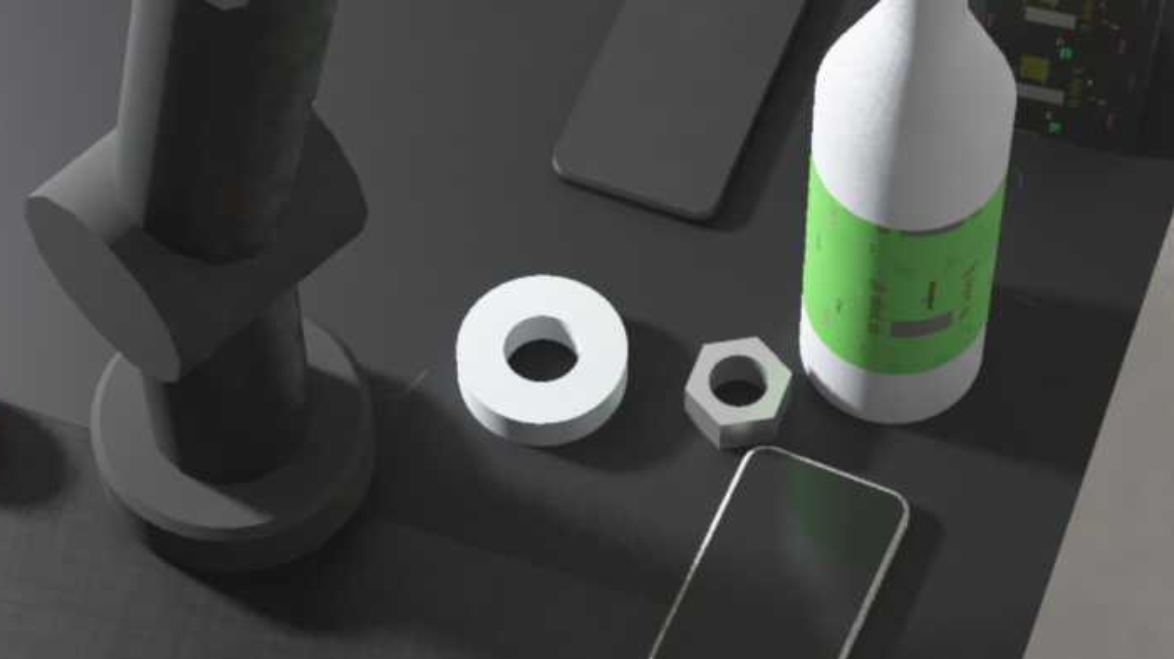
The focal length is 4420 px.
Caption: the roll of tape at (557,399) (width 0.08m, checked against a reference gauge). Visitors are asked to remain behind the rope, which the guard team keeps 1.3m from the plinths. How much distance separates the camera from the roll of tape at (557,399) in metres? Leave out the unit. 2.1
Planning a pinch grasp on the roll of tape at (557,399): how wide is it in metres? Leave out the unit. 0.08
